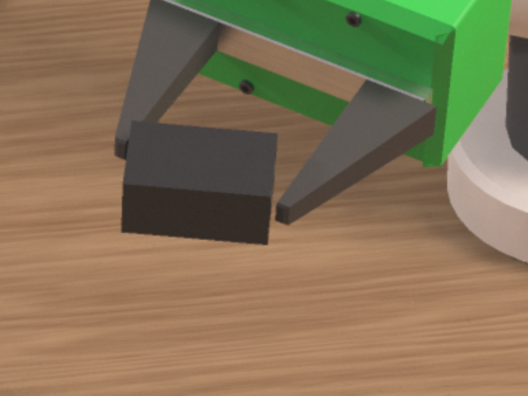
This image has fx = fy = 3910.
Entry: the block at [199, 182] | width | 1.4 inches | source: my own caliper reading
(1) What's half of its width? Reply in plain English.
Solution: That comes to 0.7 inches.
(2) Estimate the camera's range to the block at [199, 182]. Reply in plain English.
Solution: 36.3 inches.
